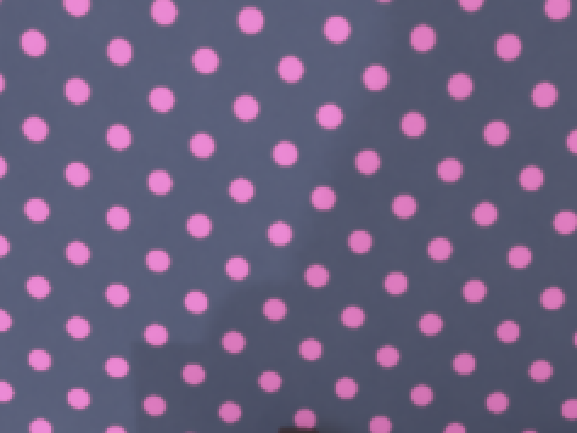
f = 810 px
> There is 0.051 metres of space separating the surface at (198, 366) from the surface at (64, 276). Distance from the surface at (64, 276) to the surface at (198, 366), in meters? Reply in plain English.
It comes to 0.051 metres.
